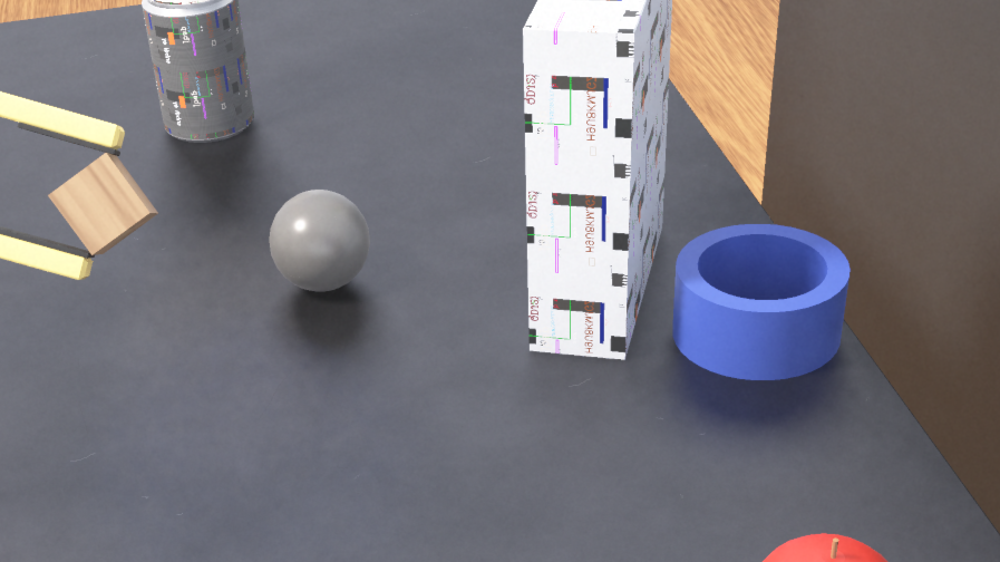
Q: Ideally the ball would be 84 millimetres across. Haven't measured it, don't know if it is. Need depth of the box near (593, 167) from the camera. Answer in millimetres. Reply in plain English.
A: Its depth is about 842 millimetres.
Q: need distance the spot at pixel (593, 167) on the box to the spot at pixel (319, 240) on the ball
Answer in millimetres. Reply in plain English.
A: The distance is about 200 millimetres.
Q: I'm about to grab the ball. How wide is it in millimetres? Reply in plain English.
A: Something like 64 millimetres.
